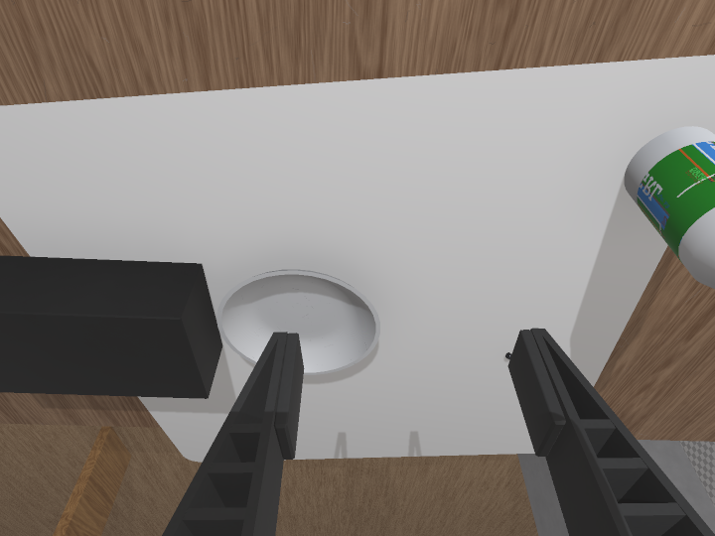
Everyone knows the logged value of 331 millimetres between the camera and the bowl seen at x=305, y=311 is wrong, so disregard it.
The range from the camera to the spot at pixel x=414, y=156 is 220 millimetres.
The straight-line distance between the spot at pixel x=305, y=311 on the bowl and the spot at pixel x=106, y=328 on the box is 114 millimetres.
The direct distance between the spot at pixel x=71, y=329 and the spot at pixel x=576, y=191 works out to 280 millimetres.
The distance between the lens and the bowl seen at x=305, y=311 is 293 millimetres.
